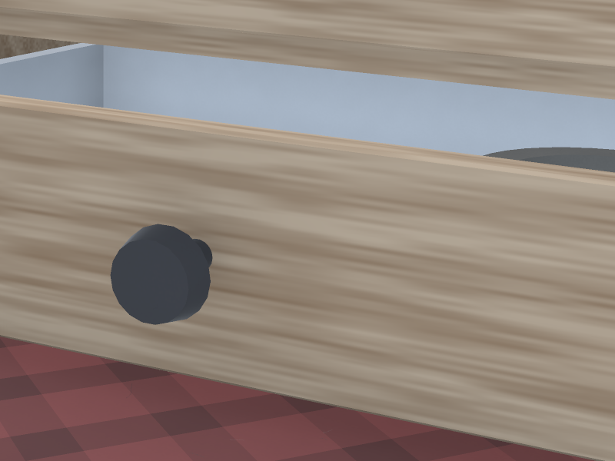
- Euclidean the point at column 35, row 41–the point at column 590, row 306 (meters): 0.34
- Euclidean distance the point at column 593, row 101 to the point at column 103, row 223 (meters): 0.236
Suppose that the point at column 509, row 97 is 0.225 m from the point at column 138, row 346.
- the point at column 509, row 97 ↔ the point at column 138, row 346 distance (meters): 0.225
